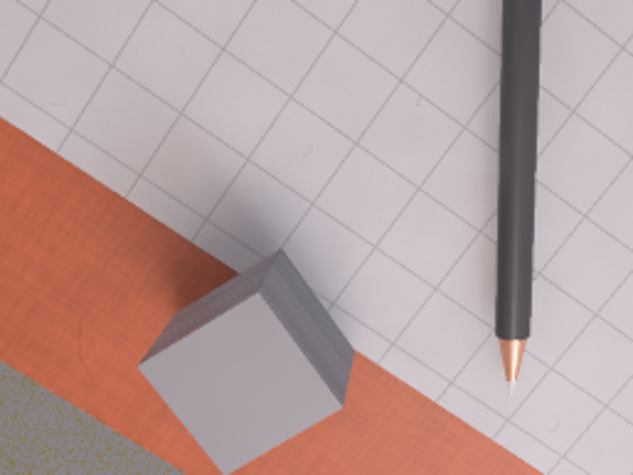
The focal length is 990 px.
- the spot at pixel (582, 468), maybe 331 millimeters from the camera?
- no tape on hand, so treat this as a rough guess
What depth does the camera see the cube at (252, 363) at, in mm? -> approximately 289 millimeters
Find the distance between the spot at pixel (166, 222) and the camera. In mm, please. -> approximately 324 millimeters
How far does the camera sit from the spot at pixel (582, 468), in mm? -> approximately 332 millimeters
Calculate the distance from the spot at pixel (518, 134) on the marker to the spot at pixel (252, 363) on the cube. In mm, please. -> approximately 102 millimeters
